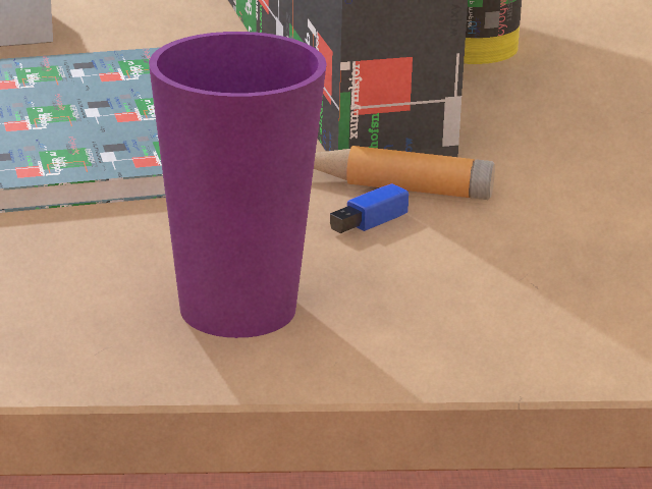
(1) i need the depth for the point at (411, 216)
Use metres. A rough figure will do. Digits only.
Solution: 0.77
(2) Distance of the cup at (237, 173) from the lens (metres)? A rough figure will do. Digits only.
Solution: 0.63
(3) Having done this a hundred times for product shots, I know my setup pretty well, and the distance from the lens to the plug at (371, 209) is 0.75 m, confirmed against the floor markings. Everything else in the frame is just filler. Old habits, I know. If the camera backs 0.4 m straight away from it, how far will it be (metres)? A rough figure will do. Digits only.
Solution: 1.15
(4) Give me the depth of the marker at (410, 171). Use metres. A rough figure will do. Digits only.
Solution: 0.78
